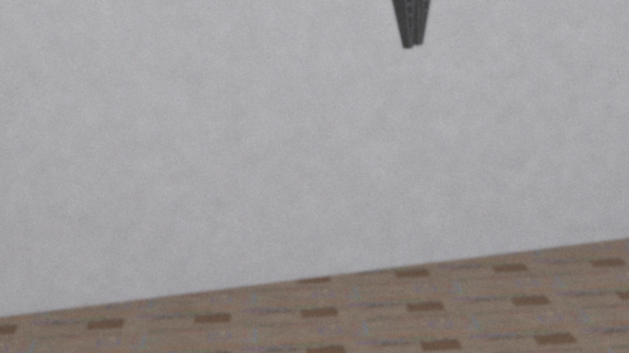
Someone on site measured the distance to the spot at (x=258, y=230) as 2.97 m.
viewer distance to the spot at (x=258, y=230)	2.97 m
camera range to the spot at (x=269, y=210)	2.97 m
